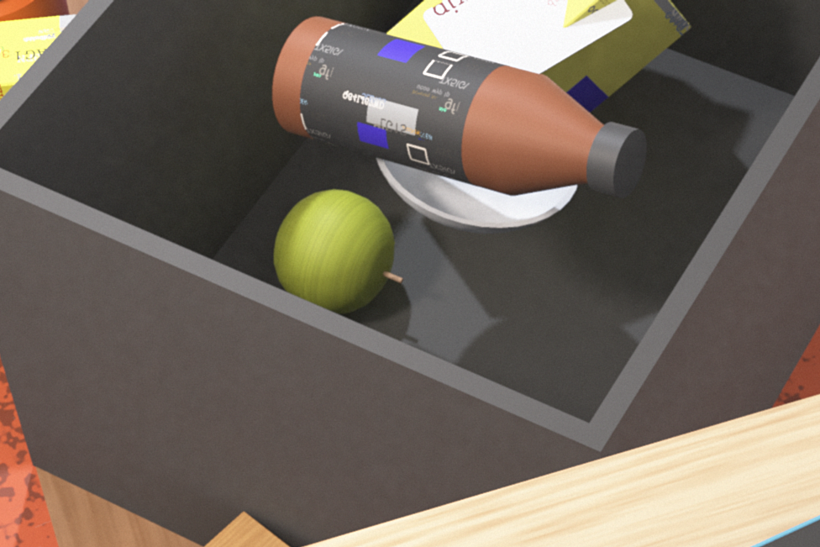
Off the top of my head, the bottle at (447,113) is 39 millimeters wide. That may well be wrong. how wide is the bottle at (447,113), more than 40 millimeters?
yes
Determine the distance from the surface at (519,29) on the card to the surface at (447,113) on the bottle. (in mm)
118 millimeters
